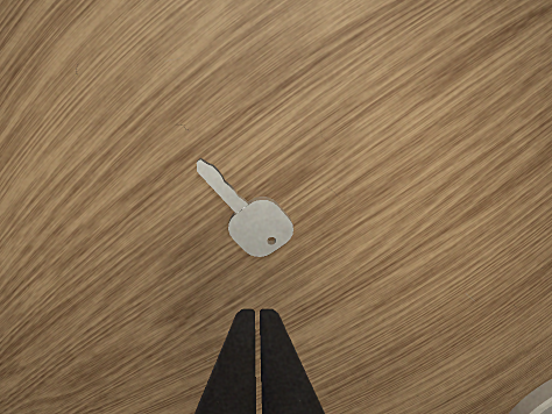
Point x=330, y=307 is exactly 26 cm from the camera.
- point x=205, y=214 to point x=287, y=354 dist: 13.9 cm
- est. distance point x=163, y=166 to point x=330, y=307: 15.1 cm
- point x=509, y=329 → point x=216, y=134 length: 31.2 cm
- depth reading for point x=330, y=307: 26 cm
